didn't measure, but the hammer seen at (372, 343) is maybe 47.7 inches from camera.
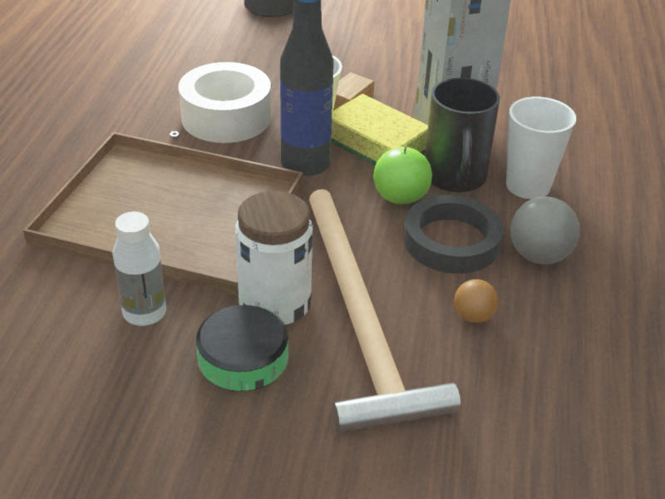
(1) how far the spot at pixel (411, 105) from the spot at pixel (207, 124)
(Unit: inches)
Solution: 10.9 inches.
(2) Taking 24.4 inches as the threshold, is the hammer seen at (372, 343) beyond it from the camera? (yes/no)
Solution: Yes.
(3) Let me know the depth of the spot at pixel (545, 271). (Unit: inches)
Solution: 39.3 inches.
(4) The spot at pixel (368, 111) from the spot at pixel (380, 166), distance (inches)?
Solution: 5.3 inches.
